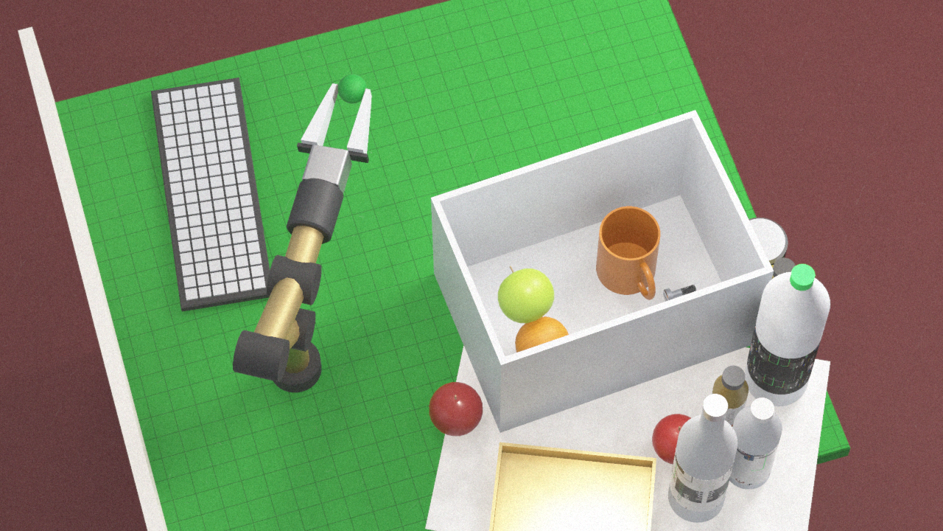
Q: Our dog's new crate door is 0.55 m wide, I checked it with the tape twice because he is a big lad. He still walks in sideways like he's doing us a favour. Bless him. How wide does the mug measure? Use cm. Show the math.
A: Depth ≈ 330.1 cm
Edge pixels: (597, 249), (657, 254)
Size in the image = √((657 − 597)² + (254 − 249)²) = 60 px
Focal length ≈ 2420 px
True size = depth × size in the image ÷ focal length = 330.1 × 60 ÷ 2420 = 8.2 cm
